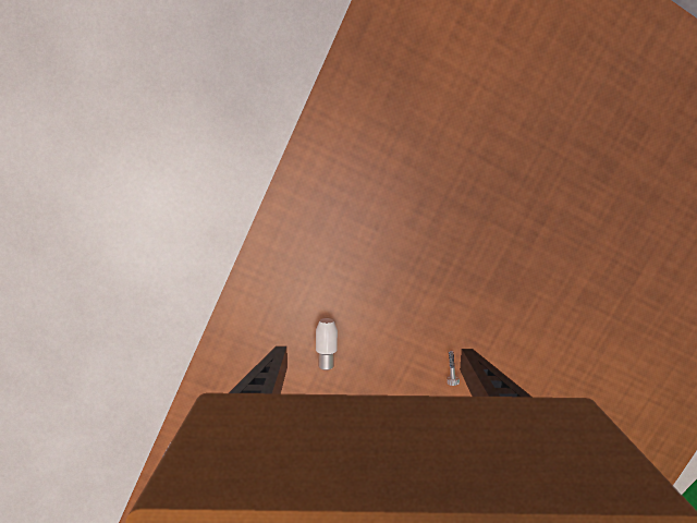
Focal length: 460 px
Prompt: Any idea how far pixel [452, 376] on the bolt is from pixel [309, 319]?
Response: 4.6 inches

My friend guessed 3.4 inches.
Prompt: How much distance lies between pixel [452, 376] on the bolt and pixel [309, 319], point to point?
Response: 4.6 inches

